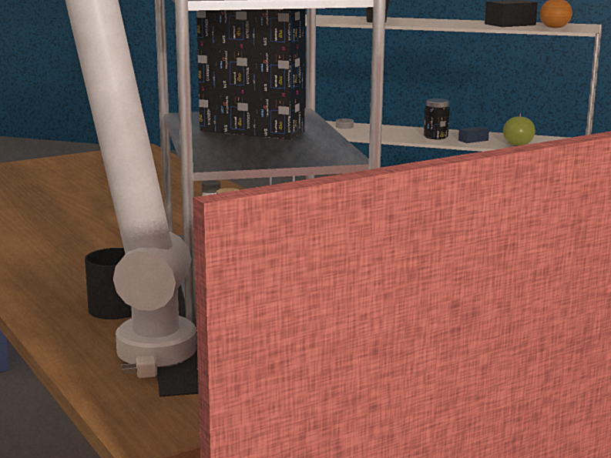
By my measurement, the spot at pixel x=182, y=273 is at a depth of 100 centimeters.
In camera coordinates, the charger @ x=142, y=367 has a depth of 96.9 centimeters.
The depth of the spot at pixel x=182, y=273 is 100 centimeters.
